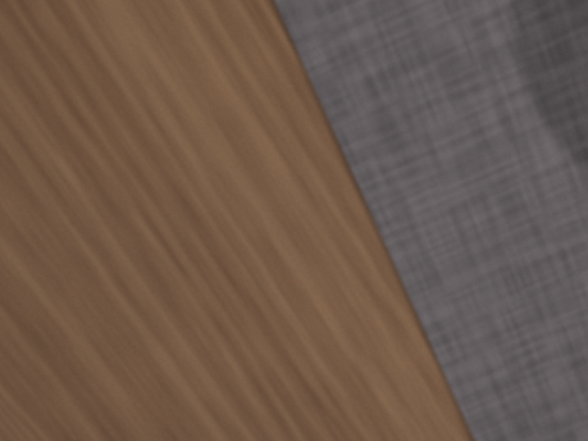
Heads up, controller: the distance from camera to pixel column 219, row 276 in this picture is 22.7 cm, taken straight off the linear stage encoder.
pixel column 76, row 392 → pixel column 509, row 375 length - 11.2 cm
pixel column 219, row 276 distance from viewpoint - 22.7 cm
